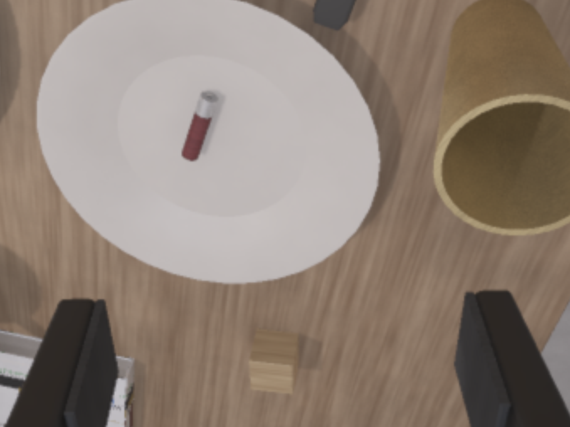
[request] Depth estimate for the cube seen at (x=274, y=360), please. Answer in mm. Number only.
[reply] 516
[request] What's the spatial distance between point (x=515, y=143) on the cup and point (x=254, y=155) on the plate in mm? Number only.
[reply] 156
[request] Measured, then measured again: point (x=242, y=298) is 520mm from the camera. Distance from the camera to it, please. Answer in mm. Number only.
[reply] 520
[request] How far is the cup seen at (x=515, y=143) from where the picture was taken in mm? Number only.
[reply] 342
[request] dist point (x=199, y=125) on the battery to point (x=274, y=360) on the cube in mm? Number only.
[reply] 183
